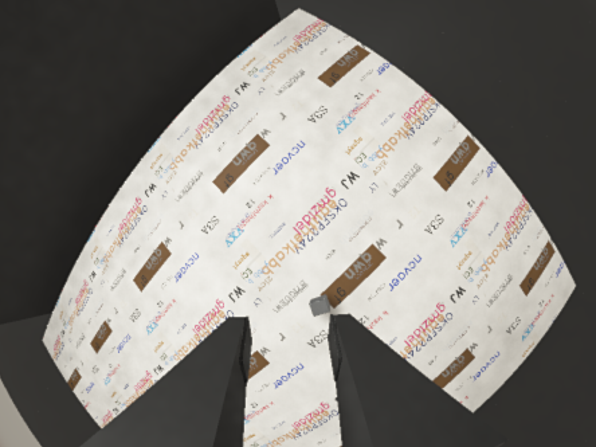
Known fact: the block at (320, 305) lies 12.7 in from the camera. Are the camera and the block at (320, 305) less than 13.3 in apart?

yes

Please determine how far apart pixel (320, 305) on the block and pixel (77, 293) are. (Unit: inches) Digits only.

20

